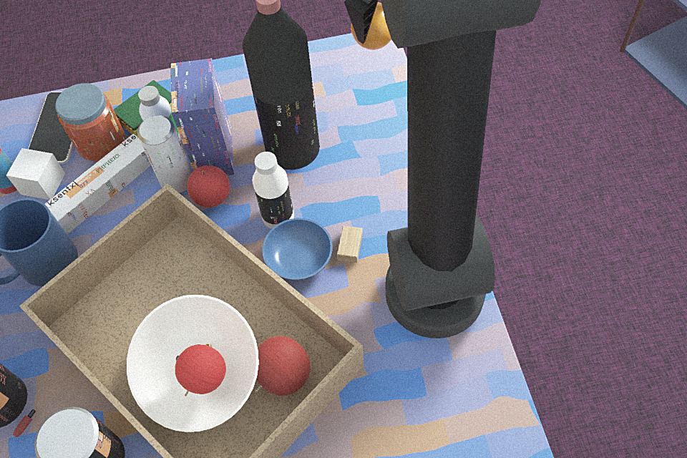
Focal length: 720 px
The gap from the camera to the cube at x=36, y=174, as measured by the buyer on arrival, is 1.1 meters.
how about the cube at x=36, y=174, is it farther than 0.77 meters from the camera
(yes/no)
Yes.

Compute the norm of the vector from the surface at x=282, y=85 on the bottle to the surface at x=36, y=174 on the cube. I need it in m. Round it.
0.42 meters.

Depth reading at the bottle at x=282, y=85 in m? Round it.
0.98 meters.

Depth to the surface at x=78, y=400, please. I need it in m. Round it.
0.97 meters.

